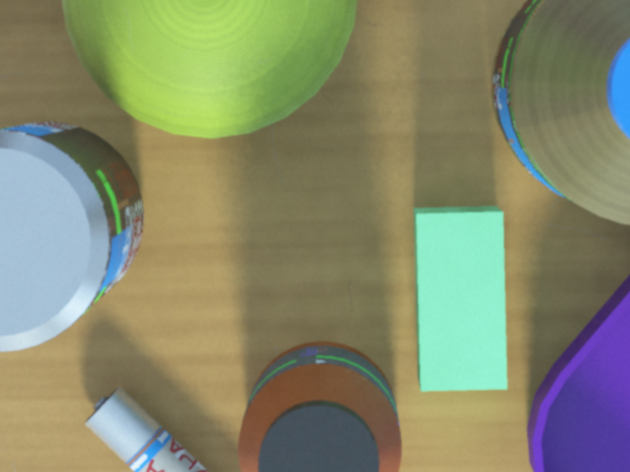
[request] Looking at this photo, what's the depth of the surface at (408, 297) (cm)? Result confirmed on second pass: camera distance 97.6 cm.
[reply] 97.6 cm.
